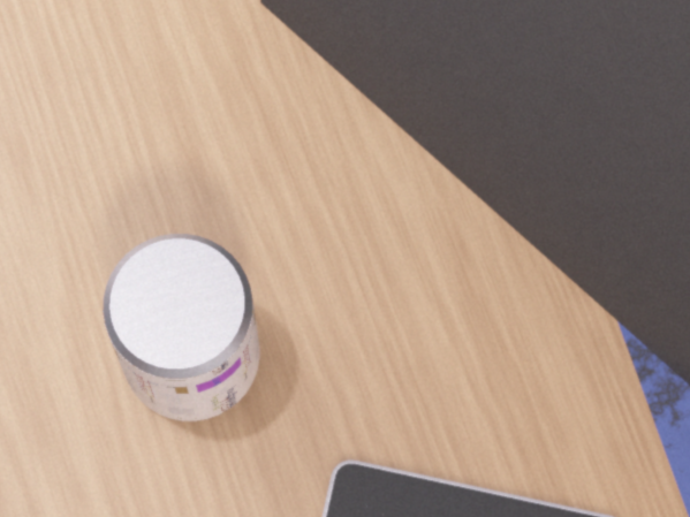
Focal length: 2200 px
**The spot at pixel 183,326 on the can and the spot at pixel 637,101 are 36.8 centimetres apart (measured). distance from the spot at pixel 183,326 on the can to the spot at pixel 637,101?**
I get 36.8 centimetres.

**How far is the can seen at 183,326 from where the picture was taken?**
The camera is 146.7 centimetres from the can seen at 183,326.

